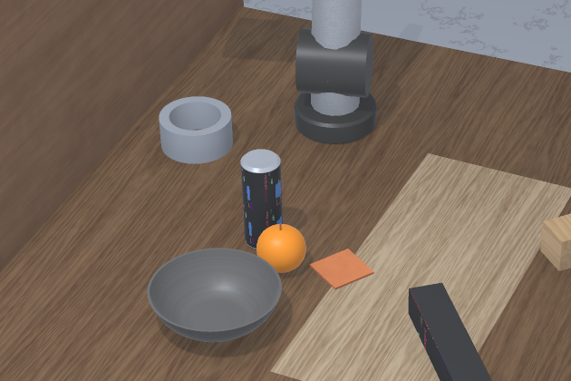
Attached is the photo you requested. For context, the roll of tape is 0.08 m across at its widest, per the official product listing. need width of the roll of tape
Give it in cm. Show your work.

Actual size ~ 8.0 cm, as given
So the width is 8.0 cm.
